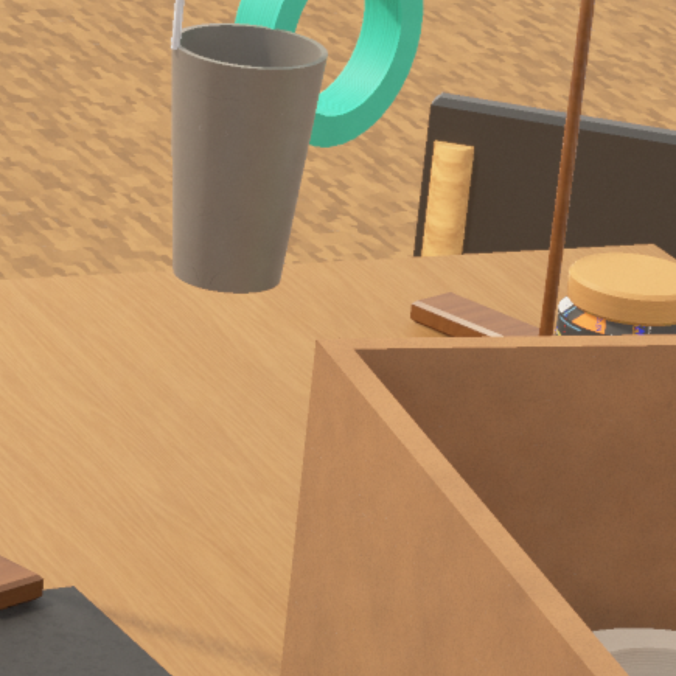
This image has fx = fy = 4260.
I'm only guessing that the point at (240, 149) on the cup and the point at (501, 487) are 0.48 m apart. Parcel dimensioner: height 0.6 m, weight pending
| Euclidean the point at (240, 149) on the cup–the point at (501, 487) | 0.26 m. |
